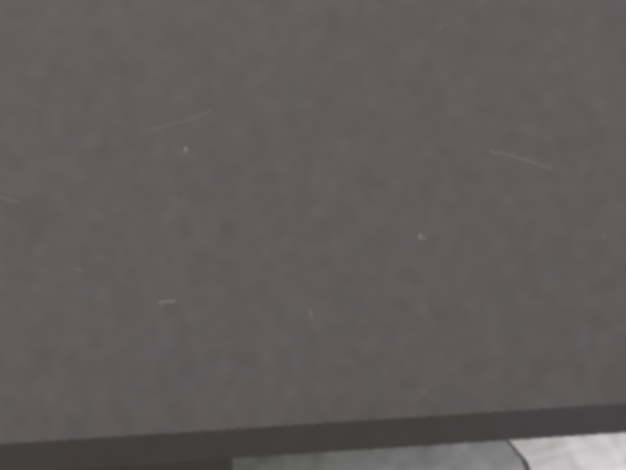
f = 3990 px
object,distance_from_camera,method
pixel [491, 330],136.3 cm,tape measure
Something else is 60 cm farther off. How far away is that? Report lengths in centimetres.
196.3
